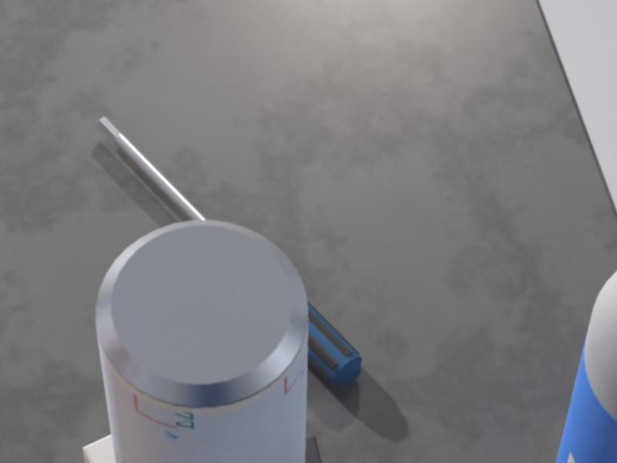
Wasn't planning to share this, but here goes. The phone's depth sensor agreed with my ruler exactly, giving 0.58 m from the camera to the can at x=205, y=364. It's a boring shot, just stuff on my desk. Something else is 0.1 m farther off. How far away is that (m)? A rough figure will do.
0.68 m
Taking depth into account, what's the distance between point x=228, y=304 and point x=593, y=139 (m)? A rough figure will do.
Roughly 1.32 m
